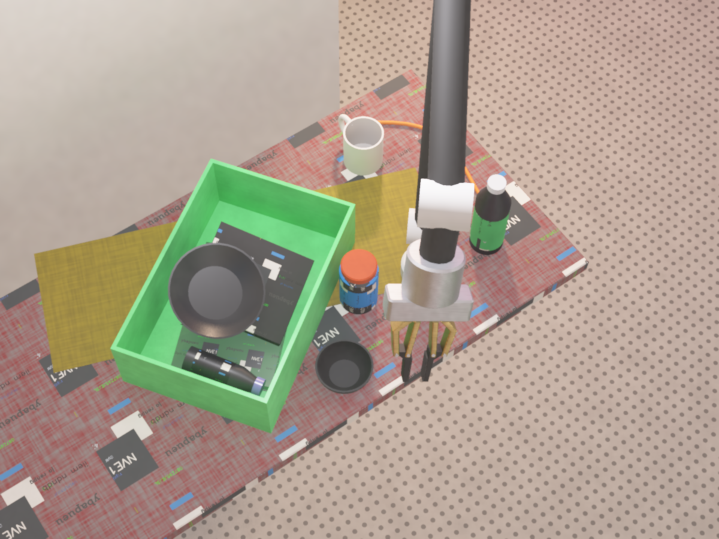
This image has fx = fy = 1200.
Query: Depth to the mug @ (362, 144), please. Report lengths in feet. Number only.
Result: 7.2
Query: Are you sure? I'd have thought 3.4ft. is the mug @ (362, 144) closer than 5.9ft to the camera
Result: nope
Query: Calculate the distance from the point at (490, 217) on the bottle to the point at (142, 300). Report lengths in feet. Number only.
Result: 1.9
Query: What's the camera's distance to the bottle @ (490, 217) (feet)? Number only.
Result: 6.5
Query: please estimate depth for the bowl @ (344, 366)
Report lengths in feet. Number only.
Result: 6.5
